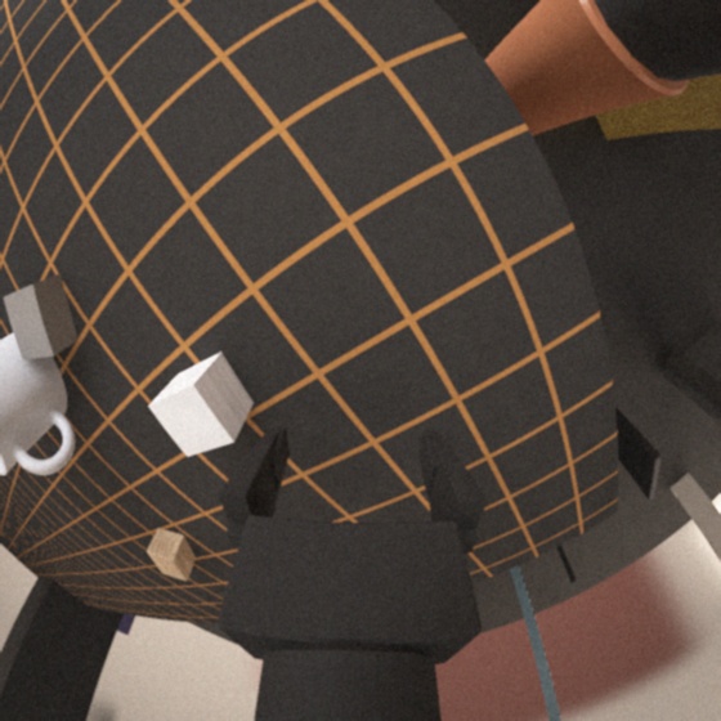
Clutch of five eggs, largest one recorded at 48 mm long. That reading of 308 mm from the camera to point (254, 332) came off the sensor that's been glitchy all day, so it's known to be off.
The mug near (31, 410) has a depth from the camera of 135 mm.
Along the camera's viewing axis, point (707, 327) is 1055 mm out.
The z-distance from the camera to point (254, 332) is 152 mm.
